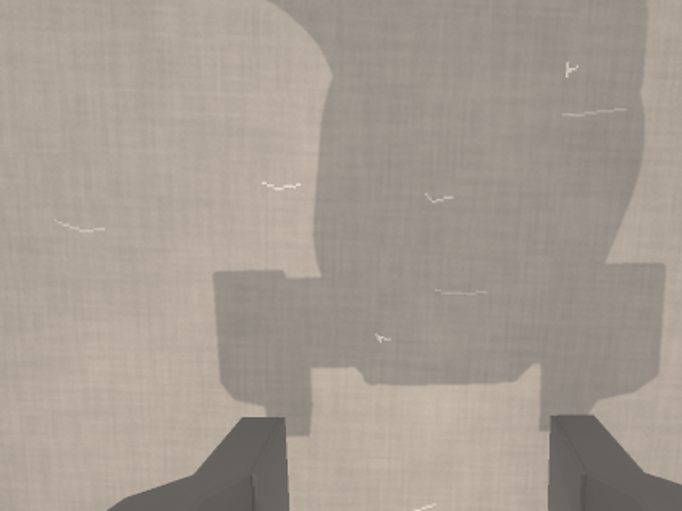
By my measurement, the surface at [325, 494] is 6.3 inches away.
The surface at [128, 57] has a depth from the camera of 5.7 inches.
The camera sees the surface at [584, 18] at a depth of 5.1 inches.
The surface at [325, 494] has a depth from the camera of 6.3 inches.
